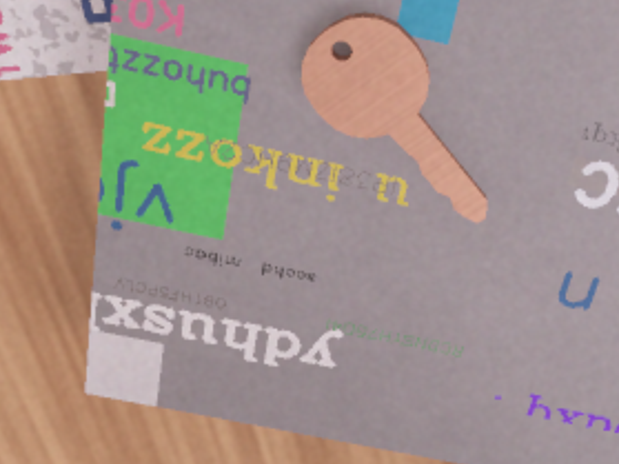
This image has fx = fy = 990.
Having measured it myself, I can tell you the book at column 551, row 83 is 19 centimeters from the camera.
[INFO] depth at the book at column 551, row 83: 19 centimeters
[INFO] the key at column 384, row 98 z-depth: 19.4 centimeters
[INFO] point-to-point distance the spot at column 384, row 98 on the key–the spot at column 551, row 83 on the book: 3.3 centimeters
